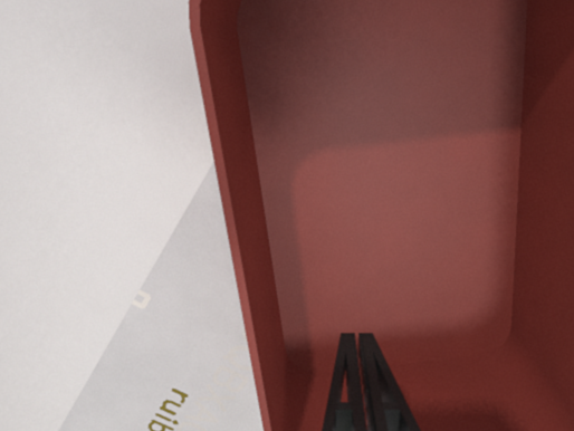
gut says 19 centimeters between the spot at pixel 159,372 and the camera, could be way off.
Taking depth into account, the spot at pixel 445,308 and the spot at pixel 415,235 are 4.3 centimeters apart.
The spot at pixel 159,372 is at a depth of 25.4 centimeters.
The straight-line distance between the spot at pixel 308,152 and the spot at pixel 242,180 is 5.2 centimeters.
